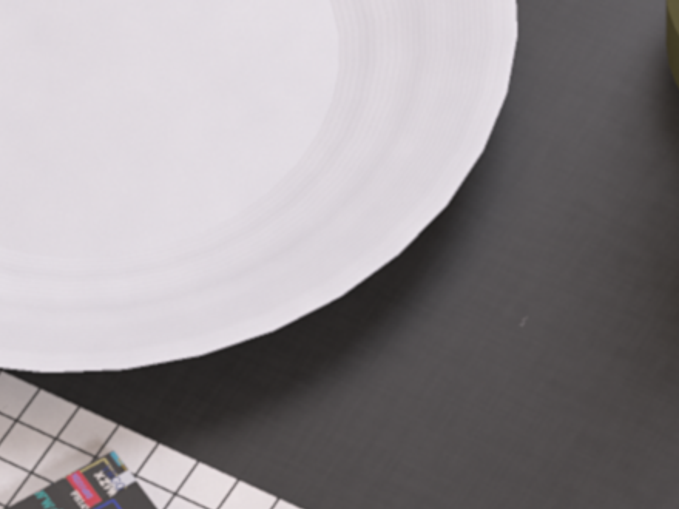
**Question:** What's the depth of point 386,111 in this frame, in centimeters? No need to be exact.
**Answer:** About 185cm

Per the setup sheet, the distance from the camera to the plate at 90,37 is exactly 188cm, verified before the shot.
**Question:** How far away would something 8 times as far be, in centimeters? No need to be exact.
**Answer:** 1504cm

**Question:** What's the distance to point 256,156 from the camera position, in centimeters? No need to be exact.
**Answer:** About 185cm

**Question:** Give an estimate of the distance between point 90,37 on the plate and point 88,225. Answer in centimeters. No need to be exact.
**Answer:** About 7cm

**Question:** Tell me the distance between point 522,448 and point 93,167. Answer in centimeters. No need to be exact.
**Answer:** About 17cm

